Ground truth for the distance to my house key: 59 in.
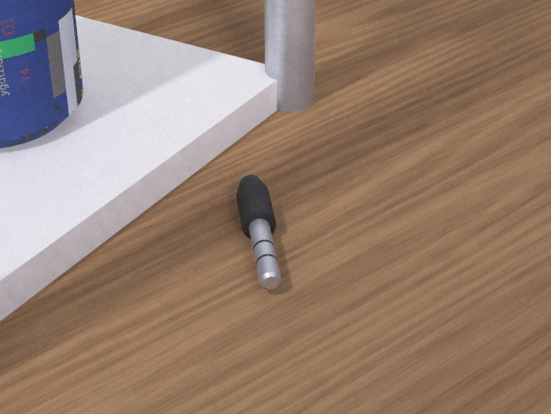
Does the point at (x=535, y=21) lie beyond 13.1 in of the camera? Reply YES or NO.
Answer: YES
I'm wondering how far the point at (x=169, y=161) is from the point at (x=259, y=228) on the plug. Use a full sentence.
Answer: Going straight from the point at (x=259, y=228) on the plug to the point at (x=169, y=161) covers 1.8 in.
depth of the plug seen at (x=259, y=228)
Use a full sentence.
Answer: The camera depth at the plug seen at (x=259, y=228) is 13.7 in.
